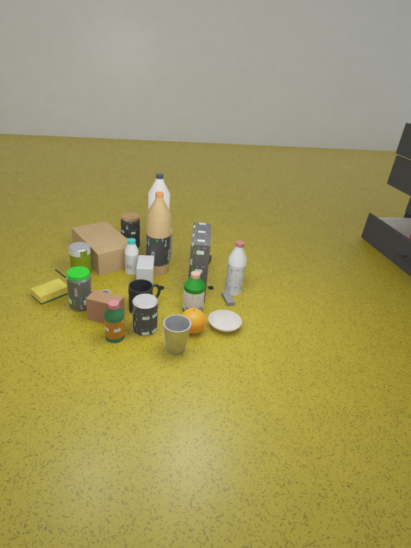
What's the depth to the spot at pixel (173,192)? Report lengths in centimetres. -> 225.2 cm.
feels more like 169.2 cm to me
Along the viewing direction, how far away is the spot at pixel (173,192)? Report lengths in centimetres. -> 225.2 cm.
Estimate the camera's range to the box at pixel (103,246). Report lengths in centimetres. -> 141 cm.
